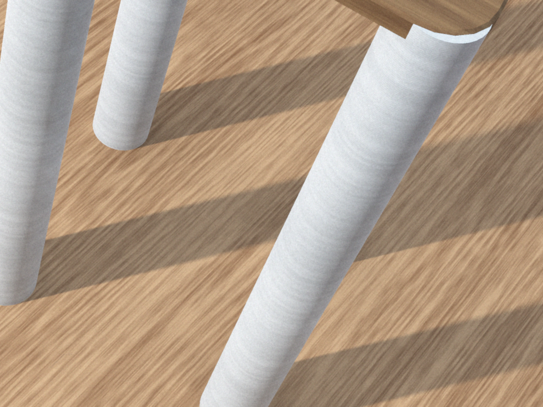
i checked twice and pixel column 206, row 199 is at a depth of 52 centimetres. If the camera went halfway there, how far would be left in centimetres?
That comes to 26 centimetres.
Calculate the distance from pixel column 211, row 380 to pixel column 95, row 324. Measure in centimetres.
It comes to 5.3 centimetres.
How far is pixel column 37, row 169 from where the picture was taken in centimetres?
That's 40.2 centimetres.
